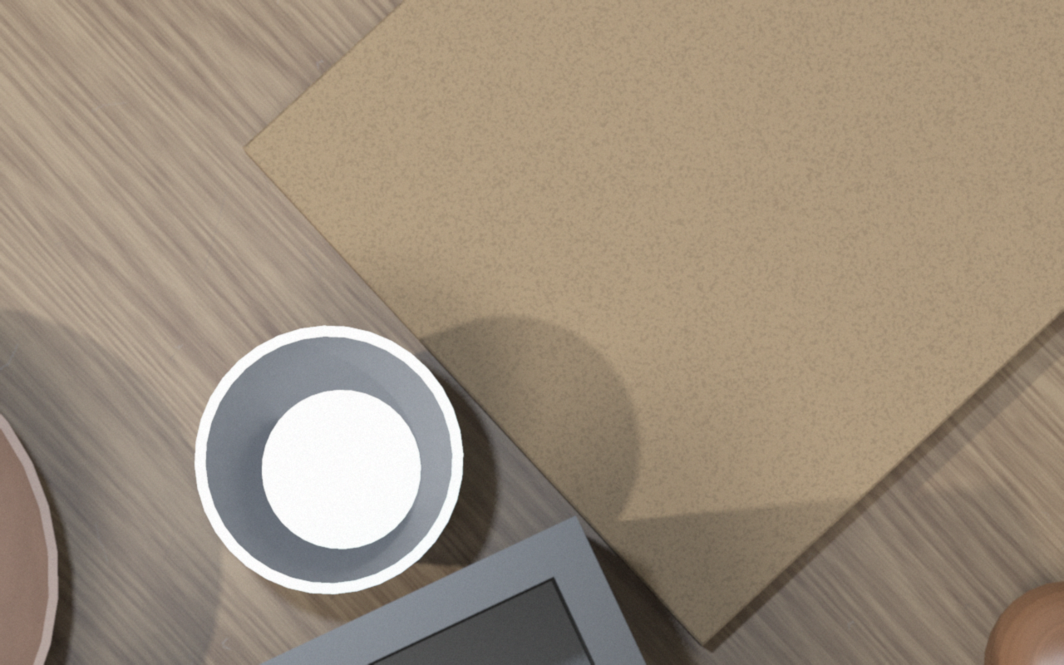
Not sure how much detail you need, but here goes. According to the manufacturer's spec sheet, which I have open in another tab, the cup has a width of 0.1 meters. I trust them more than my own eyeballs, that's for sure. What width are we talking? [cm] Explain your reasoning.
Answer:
Actual size = 10.0 cm (given)
So the width is 10.0 cm.
